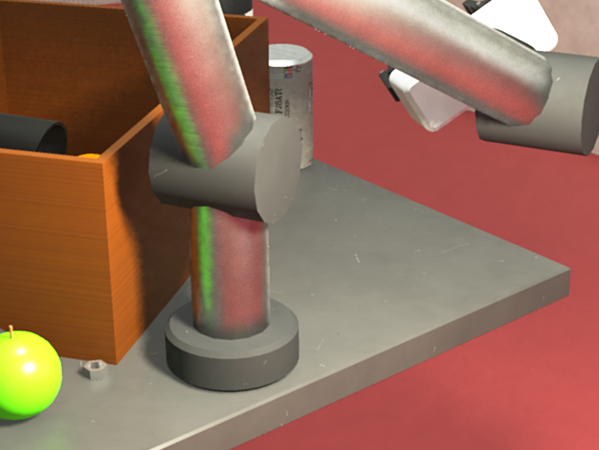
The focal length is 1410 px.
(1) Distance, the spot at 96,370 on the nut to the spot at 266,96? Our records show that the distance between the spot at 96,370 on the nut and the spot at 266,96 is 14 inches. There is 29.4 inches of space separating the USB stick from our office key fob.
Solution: 14 inches
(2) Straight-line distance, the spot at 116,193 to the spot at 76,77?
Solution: 14.2 inches
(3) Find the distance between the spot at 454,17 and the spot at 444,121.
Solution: 8.6 inches
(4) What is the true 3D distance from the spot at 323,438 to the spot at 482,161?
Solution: 40.5 inches
